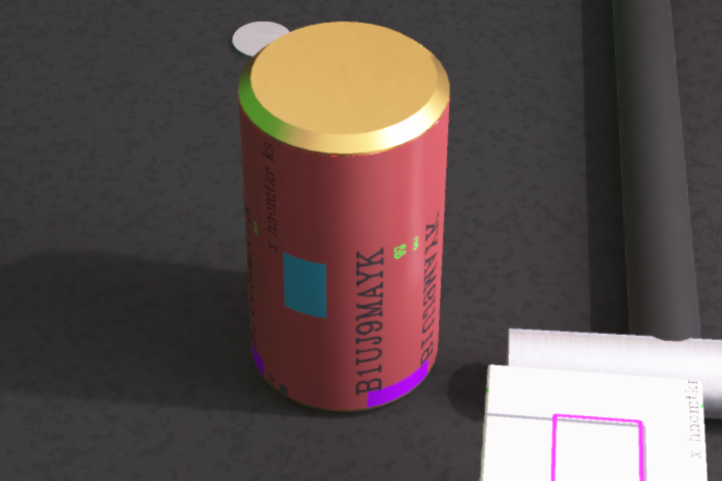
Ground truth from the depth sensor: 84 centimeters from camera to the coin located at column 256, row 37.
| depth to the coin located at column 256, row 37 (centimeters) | 84 |
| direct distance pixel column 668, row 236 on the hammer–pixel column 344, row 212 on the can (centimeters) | 16.2 |
